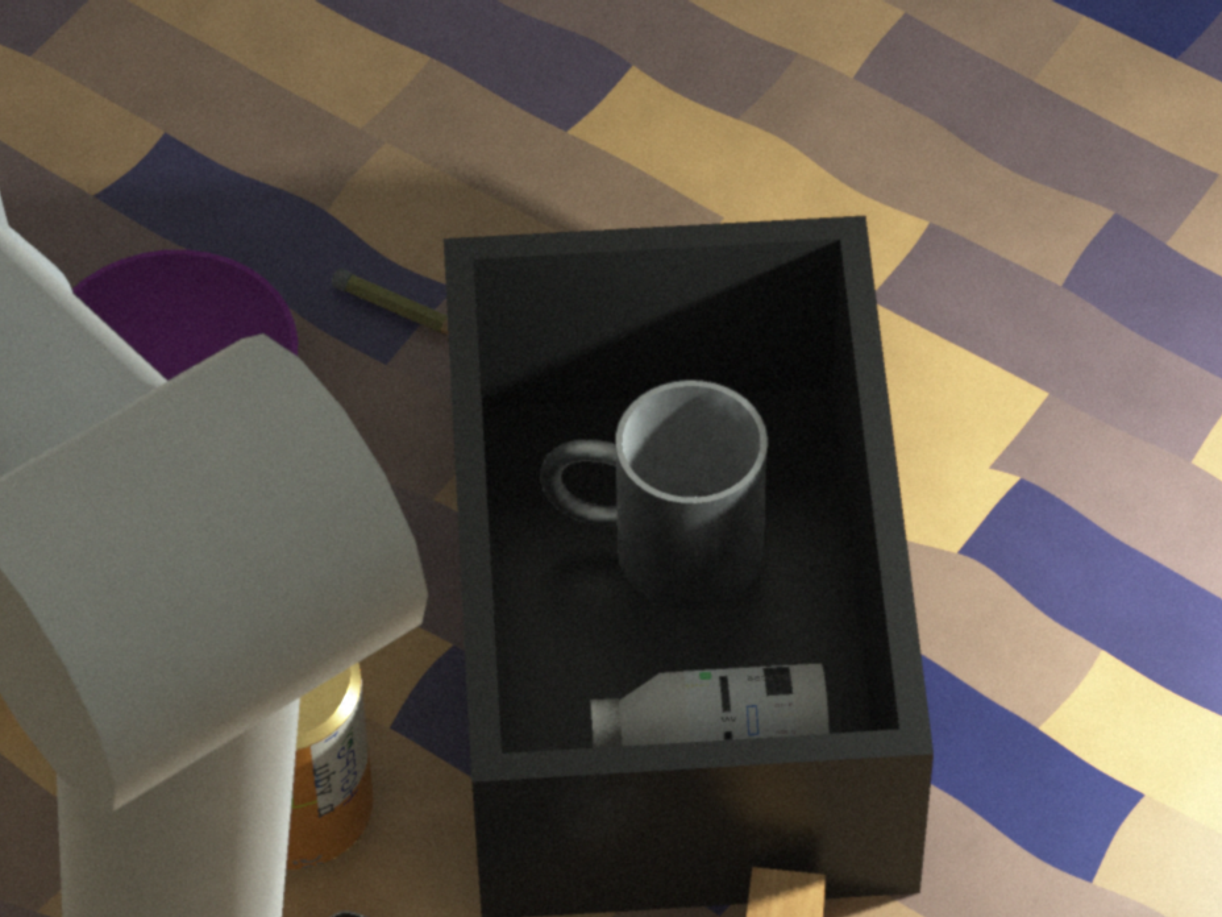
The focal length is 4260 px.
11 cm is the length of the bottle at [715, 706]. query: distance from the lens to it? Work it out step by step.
Physical size ≈ 11.0 cm, as given
Endpoints: (591, 712), (825, 698)
Size in pixels = √((825 − 591)² + (712 − 698)²) = 234 px
Depth = focal length × physical size / size in pixels = 4260 × 11.0 / 234 = 200.3 cm
